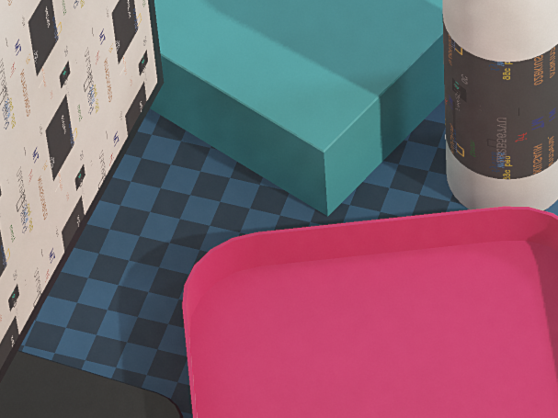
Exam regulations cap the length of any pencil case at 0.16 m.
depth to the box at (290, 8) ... 2.3 m
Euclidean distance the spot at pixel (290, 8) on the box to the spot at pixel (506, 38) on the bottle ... 0.2 m
